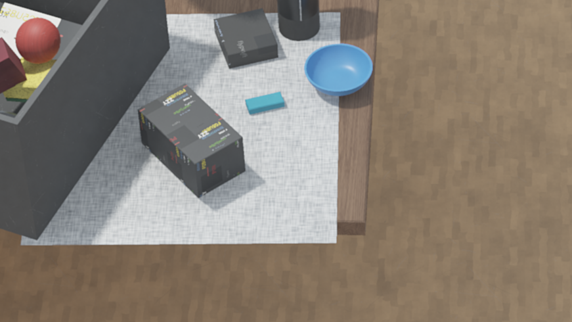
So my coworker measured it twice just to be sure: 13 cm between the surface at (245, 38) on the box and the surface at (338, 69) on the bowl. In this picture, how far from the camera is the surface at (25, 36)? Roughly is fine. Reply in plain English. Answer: 310 cm.
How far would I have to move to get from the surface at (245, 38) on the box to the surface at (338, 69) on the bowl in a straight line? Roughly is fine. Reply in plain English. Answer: I get 13 cm.
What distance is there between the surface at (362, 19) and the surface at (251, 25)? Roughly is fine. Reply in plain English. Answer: Straight line: 15 cm.
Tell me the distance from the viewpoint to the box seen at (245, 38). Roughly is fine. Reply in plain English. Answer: Depth: 323 cm.
